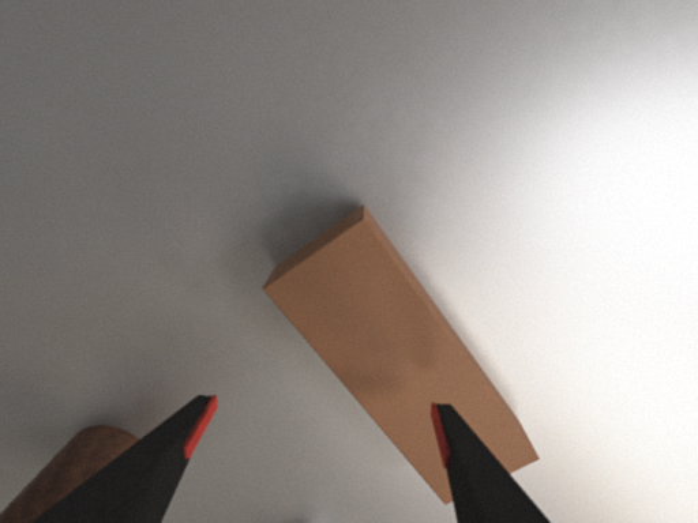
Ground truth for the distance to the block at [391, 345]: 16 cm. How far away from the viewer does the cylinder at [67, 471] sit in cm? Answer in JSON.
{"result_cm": 18.3}
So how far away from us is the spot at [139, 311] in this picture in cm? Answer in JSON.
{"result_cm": 18.9}
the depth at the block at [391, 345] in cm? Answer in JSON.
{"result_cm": 16}
